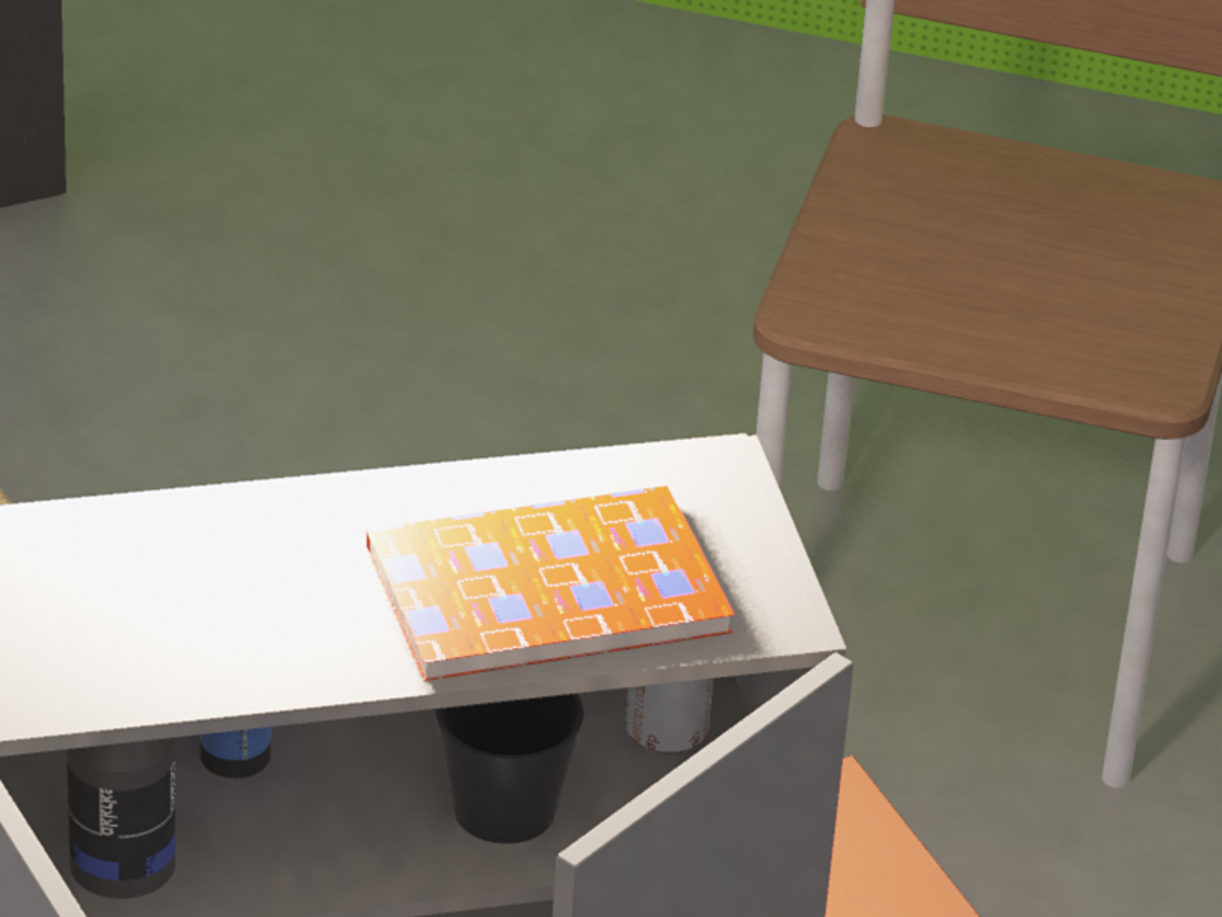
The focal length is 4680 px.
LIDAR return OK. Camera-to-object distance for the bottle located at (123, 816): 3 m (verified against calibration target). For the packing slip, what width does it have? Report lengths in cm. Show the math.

Distance from the camera = 300.0 cm, as given
Endpoints: (68, 818), (174, 818)
Apparent span = 174 - 68 = 106 px
Actual span = distance from the camera * apparent span / focal length = 300.0 * 106 / 4680 = 6.8 cm
